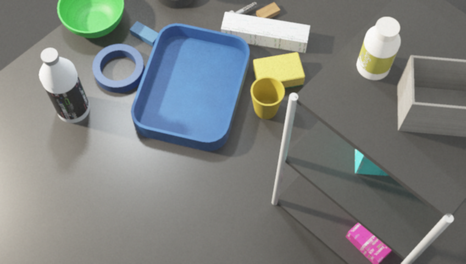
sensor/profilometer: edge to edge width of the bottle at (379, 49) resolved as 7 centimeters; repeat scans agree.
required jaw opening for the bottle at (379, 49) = 7 centimeters
